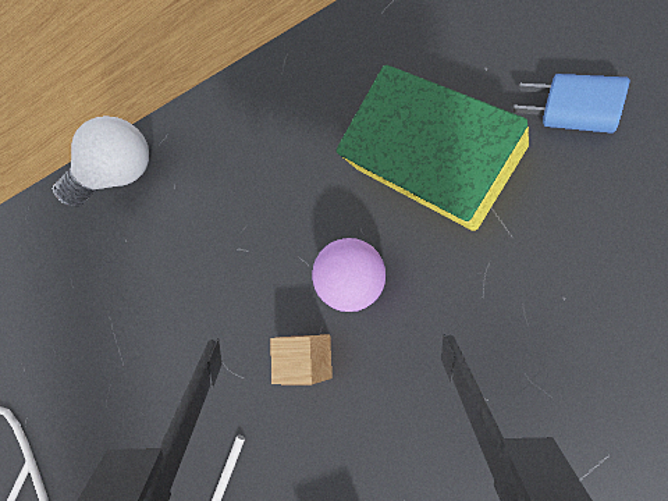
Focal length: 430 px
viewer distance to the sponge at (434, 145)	227 mm
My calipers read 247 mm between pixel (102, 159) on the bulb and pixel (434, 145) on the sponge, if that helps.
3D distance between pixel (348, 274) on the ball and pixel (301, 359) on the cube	61 mm
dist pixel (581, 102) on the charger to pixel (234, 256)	236 mm
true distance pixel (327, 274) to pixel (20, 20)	2449 mm
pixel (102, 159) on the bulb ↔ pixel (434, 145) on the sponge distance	247 mm
